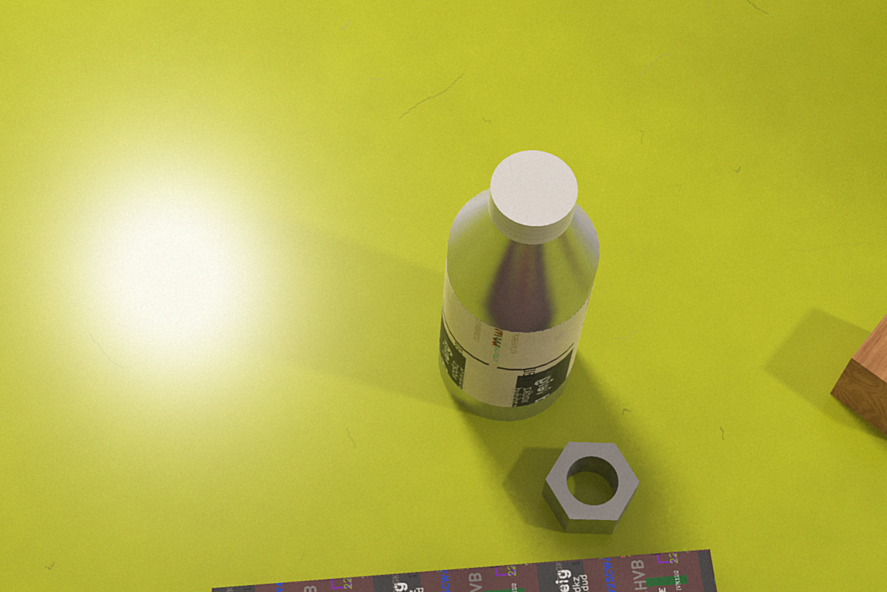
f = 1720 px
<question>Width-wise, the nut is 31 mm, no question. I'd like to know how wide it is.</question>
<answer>31 mm.</answer>
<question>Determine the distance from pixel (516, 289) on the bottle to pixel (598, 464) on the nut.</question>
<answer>About 104 mm.</answer>
